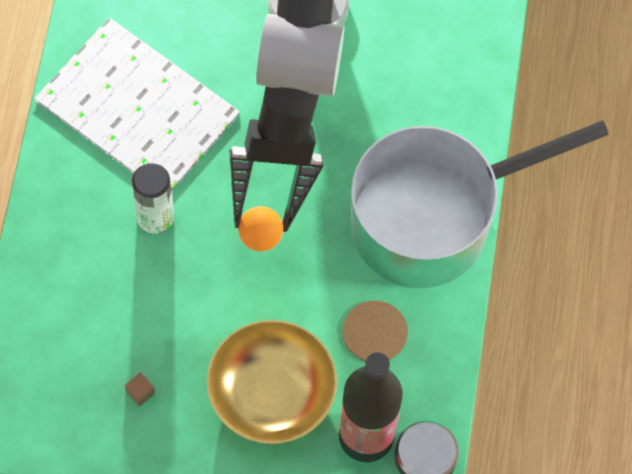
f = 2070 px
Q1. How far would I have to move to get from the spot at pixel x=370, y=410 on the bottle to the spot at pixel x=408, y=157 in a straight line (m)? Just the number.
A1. 0.48

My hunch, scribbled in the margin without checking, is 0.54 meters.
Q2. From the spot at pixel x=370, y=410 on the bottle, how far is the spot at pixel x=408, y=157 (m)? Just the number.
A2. 0.48

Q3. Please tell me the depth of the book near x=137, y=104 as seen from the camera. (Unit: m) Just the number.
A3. 2.99

